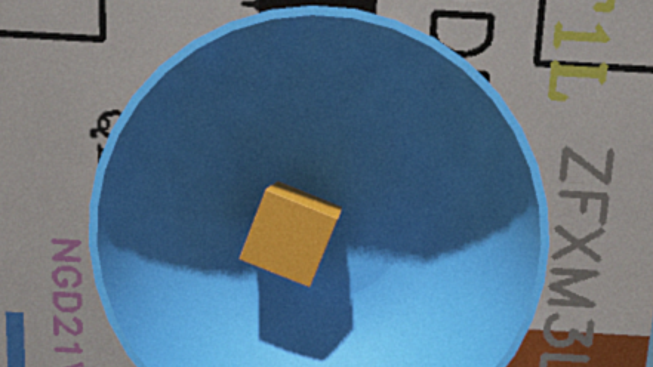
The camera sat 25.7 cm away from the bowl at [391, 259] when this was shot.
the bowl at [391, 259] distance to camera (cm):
25.7
